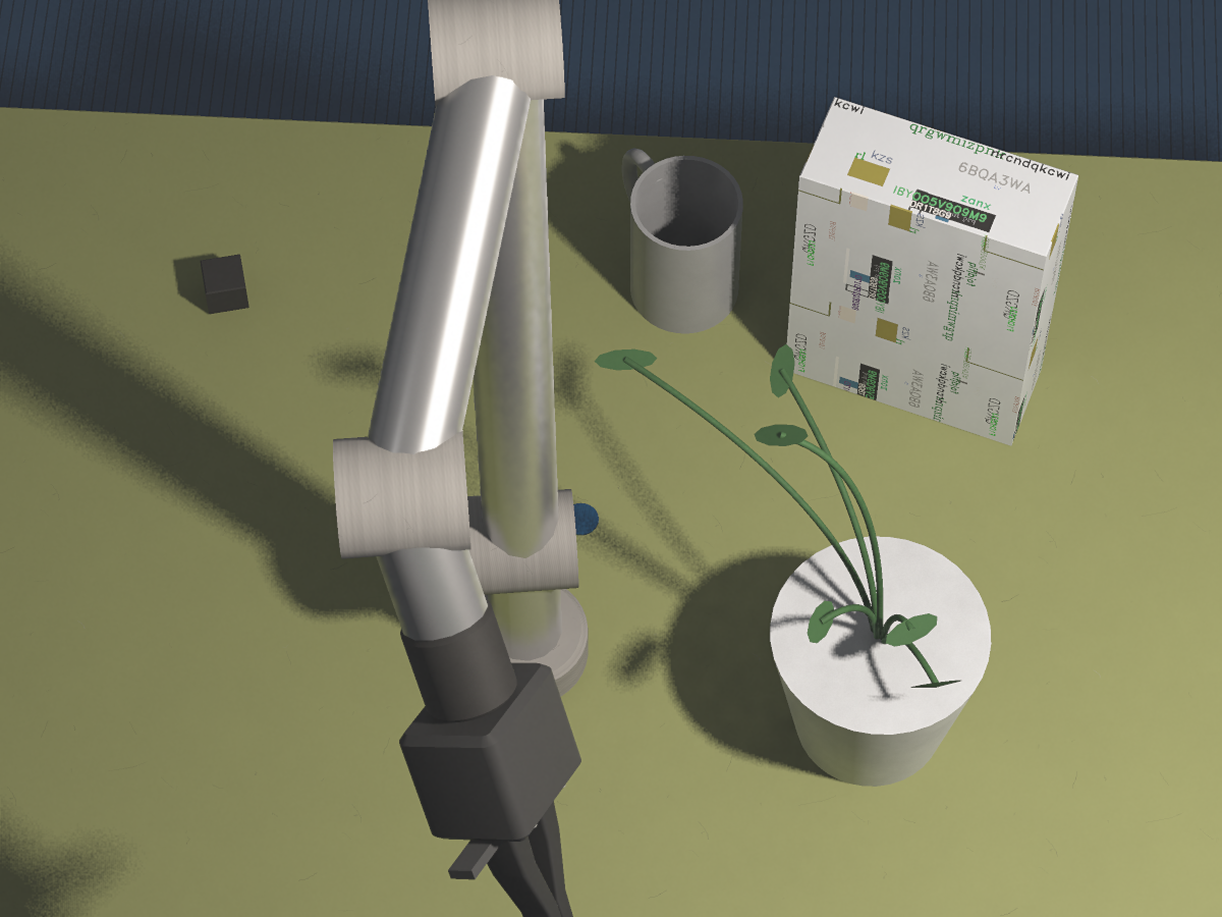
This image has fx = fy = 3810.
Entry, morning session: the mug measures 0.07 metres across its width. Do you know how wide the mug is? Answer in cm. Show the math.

Real size: about 7.0 cm (your figure)
There's nothing to calculate: the width is 7.0 cm.
